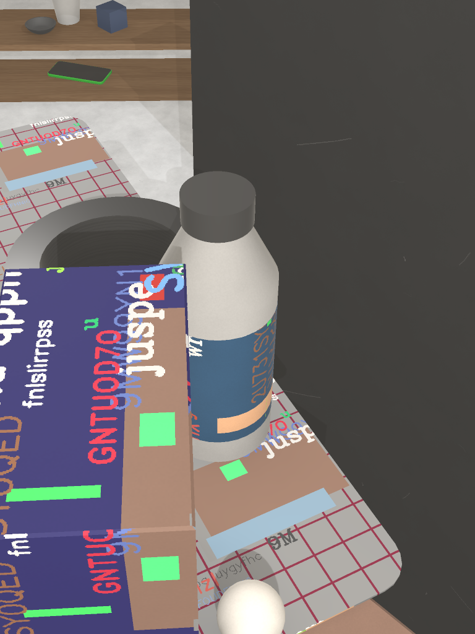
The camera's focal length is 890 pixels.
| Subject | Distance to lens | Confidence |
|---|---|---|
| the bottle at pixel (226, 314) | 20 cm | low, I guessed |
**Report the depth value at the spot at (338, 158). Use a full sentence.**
The camera is separated from the spot at (338, 158) by 76 cm.

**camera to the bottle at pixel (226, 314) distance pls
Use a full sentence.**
The depth of the bottle at pixel (226, 314) is 36 cm.

